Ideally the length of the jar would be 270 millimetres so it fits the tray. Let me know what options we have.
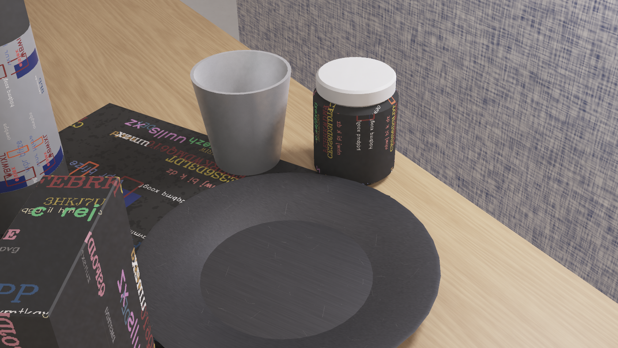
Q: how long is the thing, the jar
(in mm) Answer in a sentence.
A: The true length of the jar, not its pixel size, is 106 millimetres.
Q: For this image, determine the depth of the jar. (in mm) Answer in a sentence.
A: The distance between the lens and the jar is 558 millimetres.
